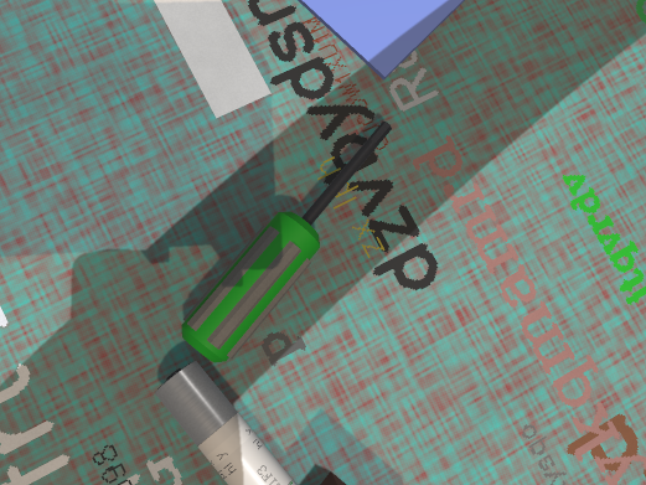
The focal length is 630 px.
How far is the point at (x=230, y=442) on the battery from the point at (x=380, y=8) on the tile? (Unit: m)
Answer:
0.187 metres
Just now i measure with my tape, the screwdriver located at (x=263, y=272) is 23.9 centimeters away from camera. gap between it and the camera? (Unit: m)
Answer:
0.239 metres
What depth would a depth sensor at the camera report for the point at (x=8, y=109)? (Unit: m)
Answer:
0.268 metres
